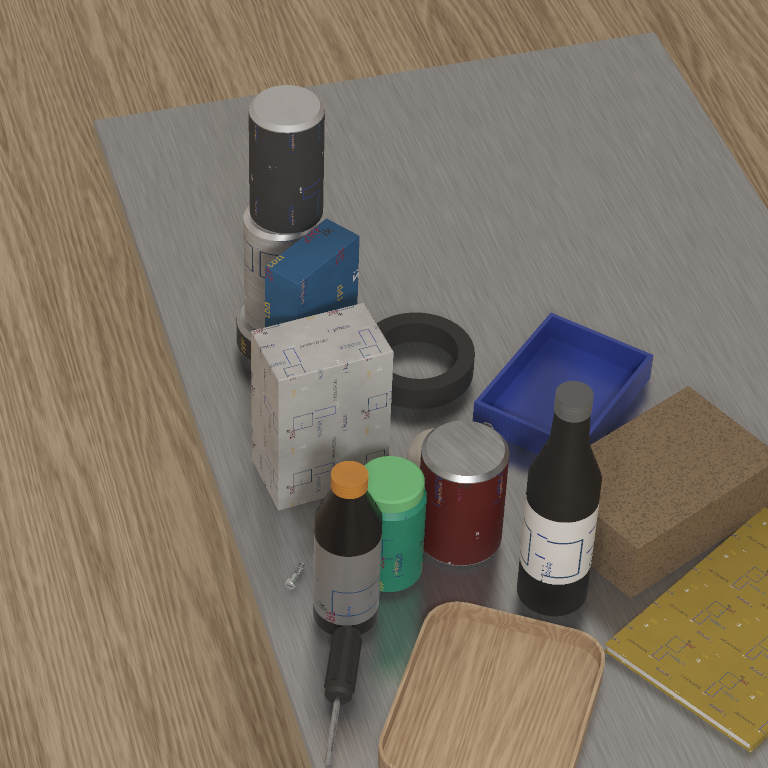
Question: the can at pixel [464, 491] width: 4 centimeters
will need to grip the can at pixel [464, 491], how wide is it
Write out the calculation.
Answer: Physical size ≈ 4.0 cm (as stated)
No estimate is needed, so the answer is 4.0 cm.
